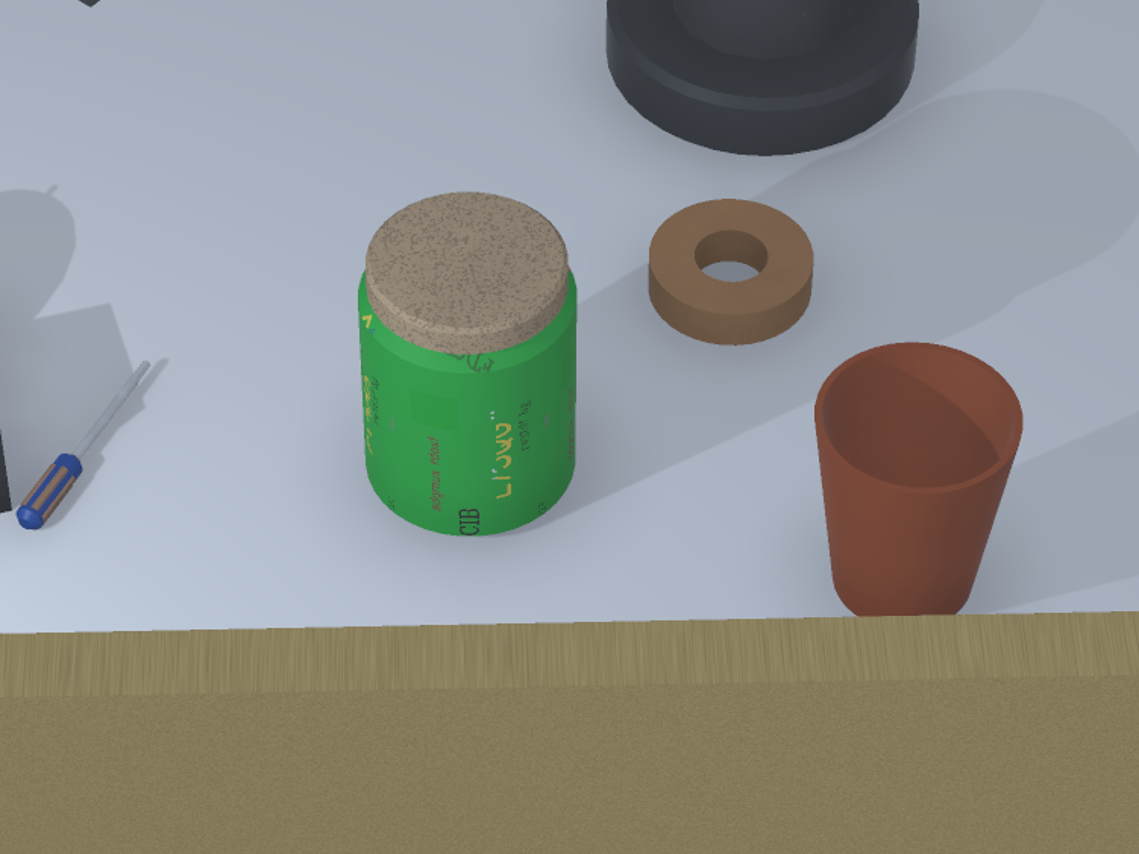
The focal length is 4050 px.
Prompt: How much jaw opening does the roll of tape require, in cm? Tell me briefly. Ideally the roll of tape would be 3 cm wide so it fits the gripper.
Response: Approximately 7 cm.

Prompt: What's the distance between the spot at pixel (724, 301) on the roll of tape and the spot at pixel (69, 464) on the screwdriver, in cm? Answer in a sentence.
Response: My estimate is 29 cm.

